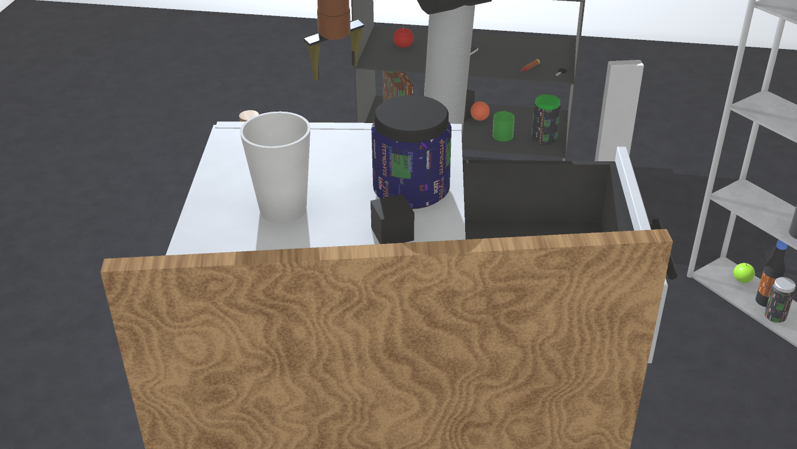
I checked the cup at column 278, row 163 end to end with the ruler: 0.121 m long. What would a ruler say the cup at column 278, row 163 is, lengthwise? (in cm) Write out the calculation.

Real size = 12.1 cm, as given
So the length is 12.1 cm.
